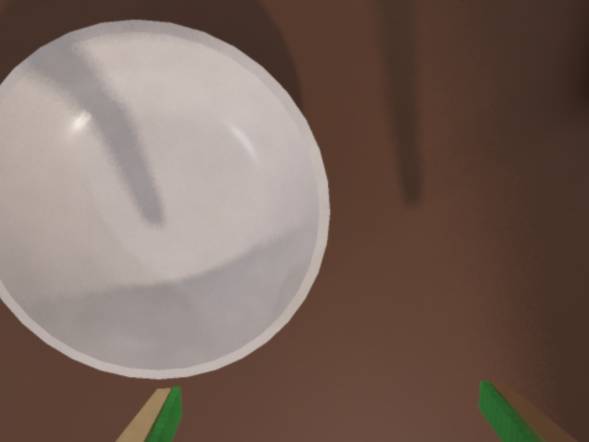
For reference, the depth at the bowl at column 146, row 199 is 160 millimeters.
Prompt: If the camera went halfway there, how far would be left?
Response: 80 millimeters.

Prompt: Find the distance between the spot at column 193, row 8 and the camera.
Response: 151 millimeters.

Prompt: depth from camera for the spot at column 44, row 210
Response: 155 millimeters.

